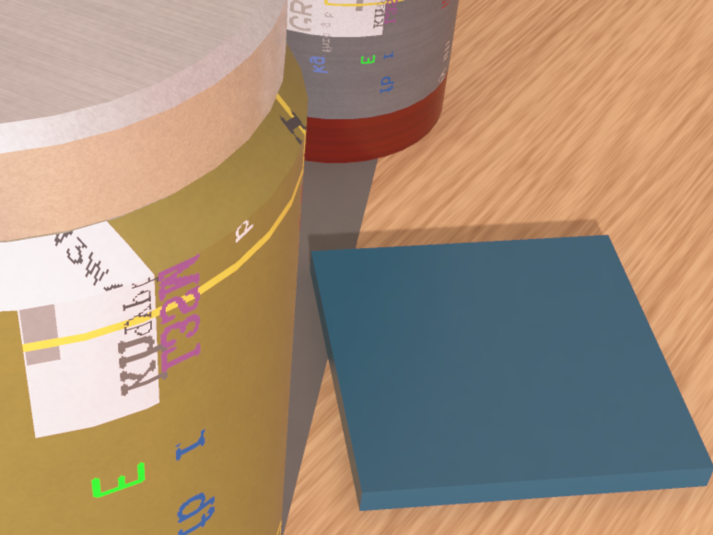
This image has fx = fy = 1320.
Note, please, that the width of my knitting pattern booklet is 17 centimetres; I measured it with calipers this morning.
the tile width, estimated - 8 centimetres
